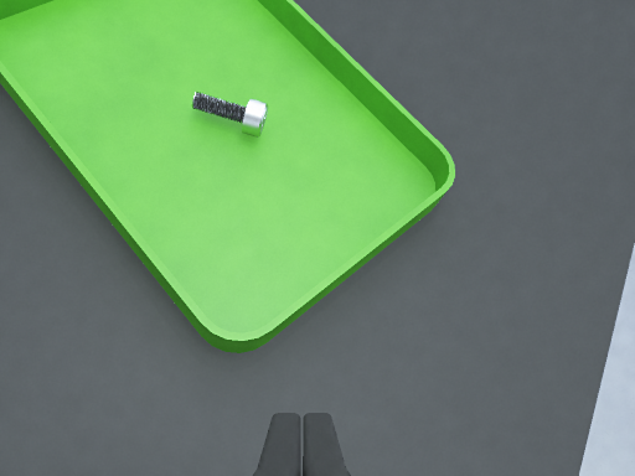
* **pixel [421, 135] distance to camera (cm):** 35
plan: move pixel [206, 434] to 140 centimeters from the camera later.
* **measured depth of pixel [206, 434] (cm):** 26
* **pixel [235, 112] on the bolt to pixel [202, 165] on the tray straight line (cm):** 4
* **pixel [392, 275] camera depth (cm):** 32
